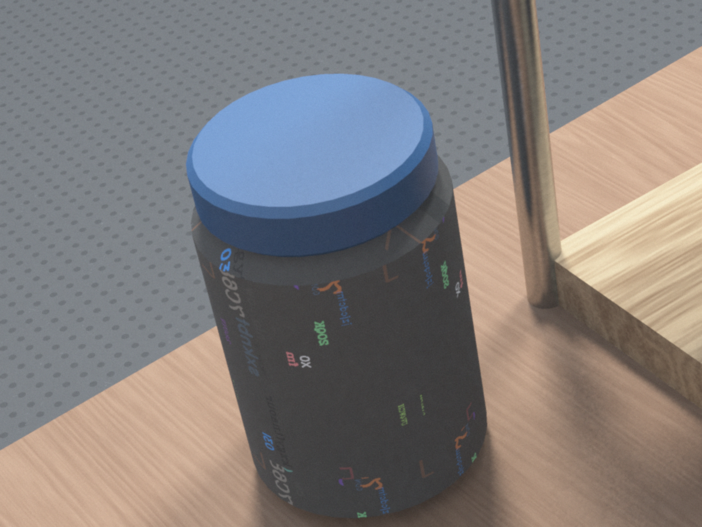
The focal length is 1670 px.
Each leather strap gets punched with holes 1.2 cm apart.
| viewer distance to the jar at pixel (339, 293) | 40.2 cm |
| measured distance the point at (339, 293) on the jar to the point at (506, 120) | 10.1 cm |
